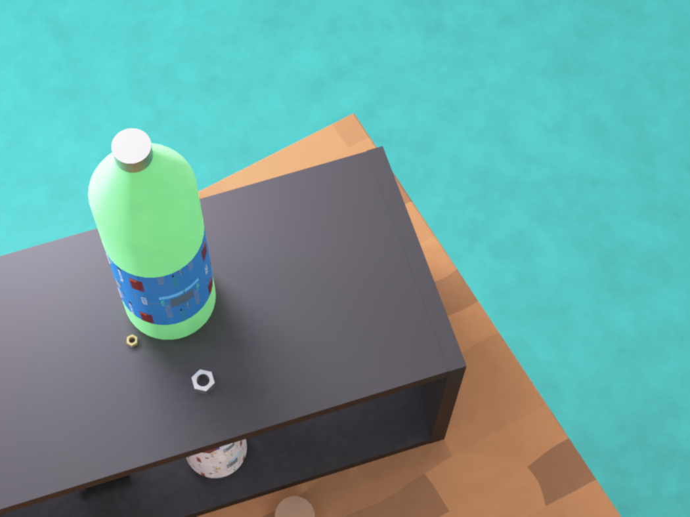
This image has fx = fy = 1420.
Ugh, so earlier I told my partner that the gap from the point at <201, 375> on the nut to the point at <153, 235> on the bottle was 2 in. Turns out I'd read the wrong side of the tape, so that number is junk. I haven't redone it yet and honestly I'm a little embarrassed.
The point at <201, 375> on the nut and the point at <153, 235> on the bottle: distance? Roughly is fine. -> 9 in
